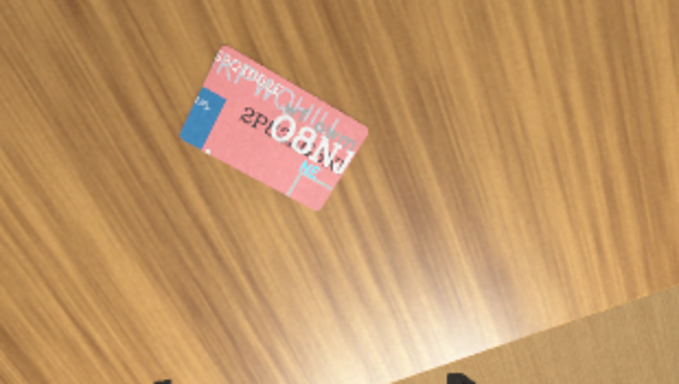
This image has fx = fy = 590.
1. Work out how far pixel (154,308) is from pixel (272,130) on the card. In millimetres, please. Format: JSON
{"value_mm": 133}
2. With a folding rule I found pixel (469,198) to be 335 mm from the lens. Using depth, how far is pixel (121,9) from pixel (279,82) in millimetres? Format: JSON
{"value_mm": 82}
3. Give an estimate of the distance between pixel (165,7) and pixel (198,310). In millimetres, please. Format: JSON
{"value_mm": 170}
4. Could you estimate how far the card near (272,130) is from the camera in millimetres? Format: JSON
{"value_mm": 314}
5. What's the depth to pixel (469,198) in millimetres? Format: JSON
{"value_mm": 335}
